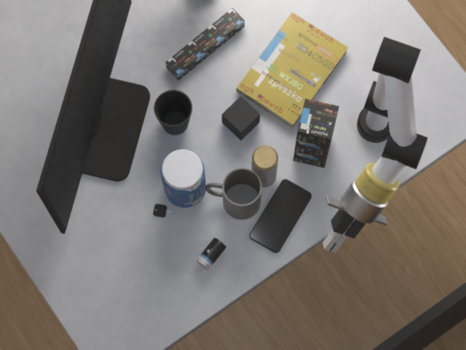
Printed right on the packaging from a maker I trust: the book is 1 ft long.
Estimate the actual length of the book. 1 ft
